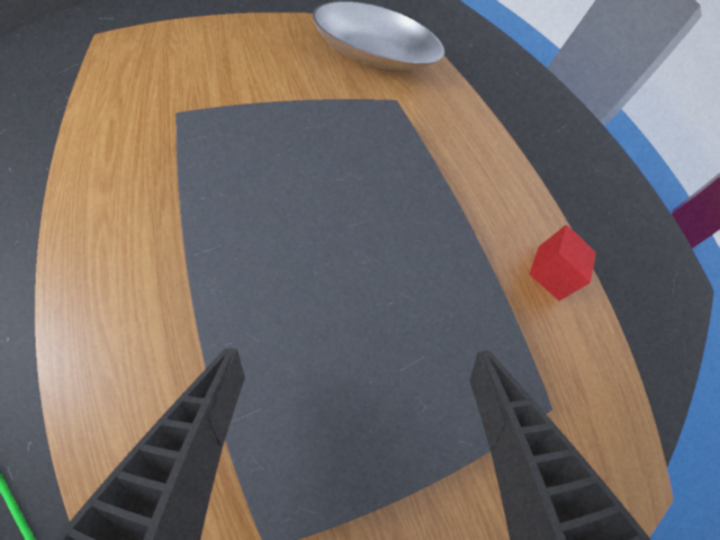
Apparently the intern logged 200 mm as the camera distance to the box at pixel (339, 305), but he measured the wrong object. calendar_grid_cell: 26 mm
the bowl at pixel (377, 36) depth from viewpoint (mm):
352
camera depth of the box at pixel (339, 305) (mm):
166
